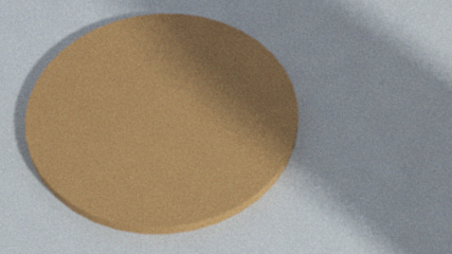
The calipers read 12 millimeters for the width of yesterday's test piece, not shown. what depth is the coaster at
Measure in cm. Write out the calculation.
Real size ~ 8.5 cm
Opposite edges: (25, 123), (297, 123)
Size in the image = 297 - 25 = 272 px
Focal length ~ 990 px
Distance from the camera = focal length * real size / size in the image = 990 * 8.5 / 272 = 30.9 cm
